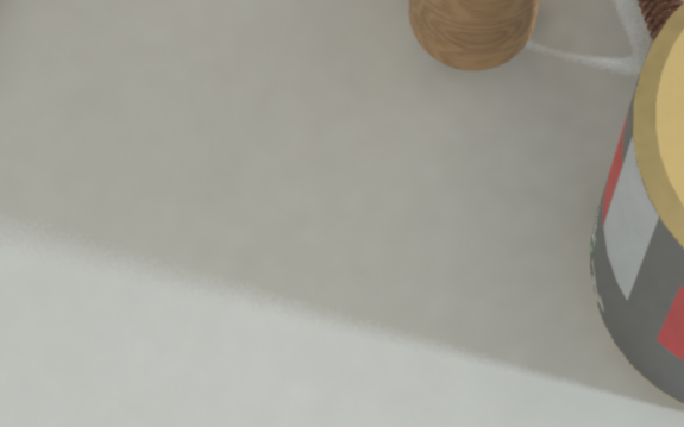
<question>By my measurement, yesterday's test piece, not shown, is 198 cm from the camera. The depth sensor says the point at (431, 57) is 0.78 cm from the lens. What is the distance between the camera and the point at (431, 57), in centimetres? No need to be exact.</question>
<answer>That 0.78 cm doesn't fit this picture. I'd estimate 72 cm.</answer>
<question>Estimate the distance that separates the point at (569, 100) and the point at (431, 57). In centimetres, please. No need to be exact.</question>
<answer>3 cm.</answer>
